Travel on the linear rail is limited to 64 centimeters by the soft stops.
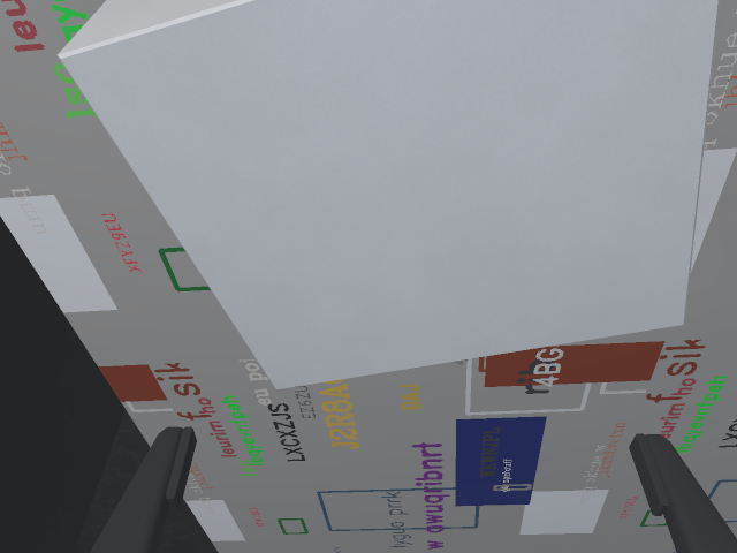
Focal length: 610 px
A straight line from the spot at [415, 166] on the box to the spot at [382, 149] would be 1 centimeter long.
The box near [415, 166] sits 16.2 centimeters from the camera.
